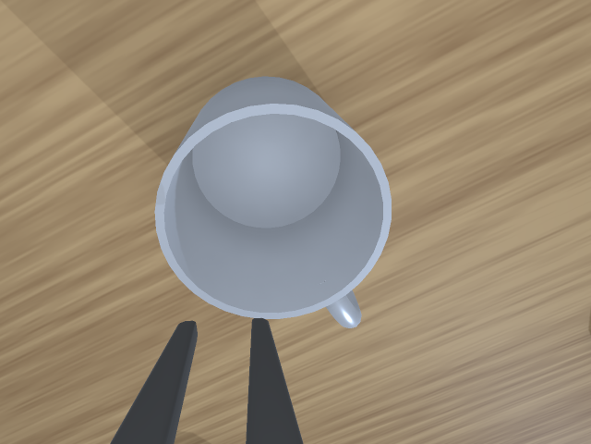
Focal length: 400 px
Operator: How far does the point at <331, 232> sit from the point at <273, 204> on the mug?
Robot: 1.6 inches
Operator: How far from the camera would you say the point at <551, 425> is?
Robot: 12.8 inches
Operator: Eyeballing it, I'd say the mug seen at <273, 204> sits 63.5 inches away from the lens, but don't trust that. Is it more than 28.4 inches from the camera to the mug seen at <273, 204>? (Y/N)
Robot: N
